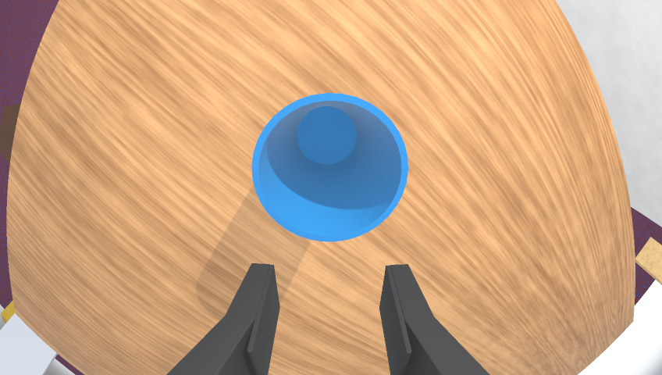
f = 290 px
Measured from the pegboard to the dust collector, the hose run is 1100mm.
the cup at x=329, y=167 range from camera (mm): 193
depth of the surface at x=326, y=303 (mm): 252
